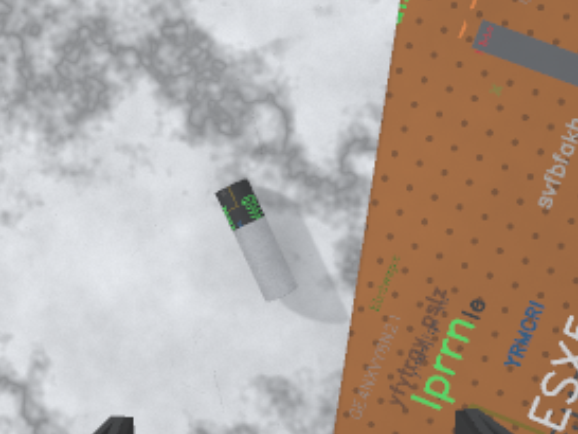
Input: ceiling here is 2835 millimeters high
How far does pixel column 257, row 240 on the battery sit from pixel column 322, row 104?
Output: 91 millimeters
